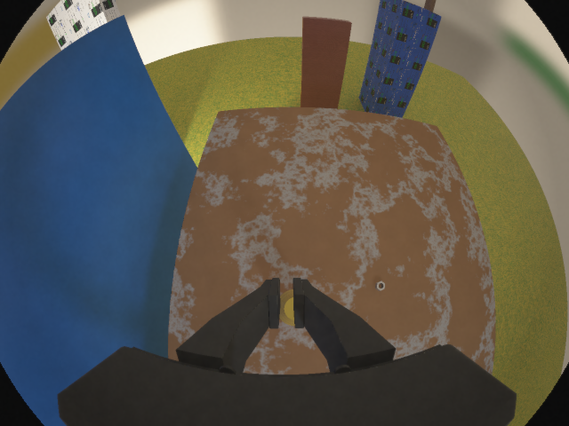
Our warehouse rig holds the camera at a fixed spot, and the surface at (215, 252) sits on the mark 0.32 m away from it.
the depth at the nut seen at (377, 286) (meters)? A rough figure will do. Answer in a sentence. It's 0.28 m away.
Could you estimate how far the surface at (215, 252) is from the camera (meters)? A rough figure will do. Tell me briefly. 0.32 m.
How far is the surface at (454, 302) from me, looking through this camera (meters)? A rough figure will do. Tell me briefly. 0.26 m from the camera.
